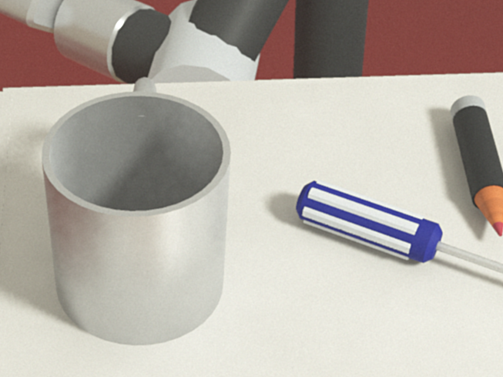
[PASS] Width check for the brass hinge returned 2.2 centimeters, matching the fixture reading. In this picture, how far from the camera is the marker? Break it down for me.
Actual size ≈ 1.7 cm
Endpoints: (464, 170), (500, 161)
Size in the image = √((500 - 464)² + (170 - 161)²) = 37 px
Focal length ≈ 1110 px
Depth = focal length · actual size / size in the image = 1110 · 1.7 / 37 = 51.0 cm
